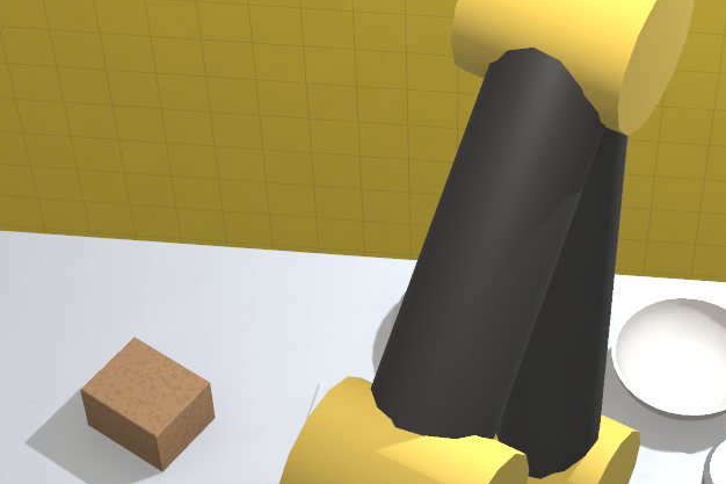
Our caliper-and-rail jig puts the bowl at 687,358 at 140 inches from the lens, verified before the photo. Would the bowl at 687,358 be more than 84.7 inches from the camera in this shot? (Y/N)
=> Y
